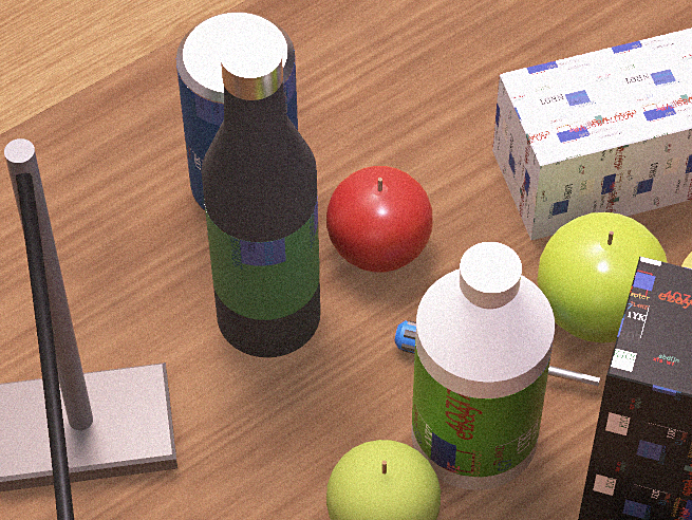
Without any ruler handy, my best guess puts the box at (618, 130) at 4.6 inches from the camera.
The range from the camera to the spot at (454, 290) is 39.2 inches.
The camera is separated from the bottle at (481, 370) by 39.2 inches.
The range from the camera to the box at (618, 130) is 44.8 inches.
